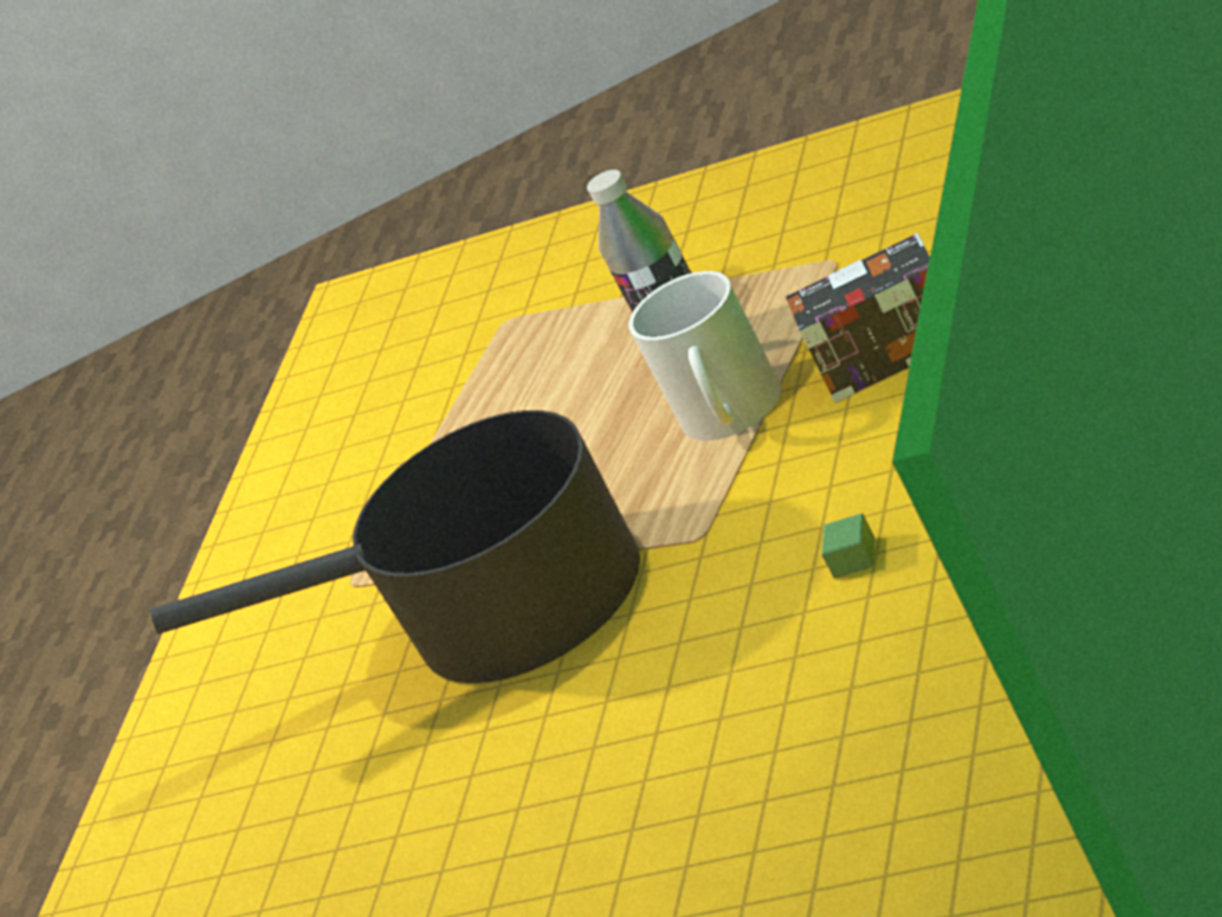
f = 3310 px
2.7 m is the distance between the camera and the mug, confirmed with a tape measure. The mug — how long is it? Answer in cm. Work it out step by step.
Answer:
Depth = 270.0 cm (from the question)
Edge pixels: (668, 282), (741, 429)
Size in the image = sqrt((741 - 668)^2 + (429 - 282)^2) = 164 px
Actual size = depth * size in the image / focal length = 270.0 * 164 / 3310 = 13.4 cm
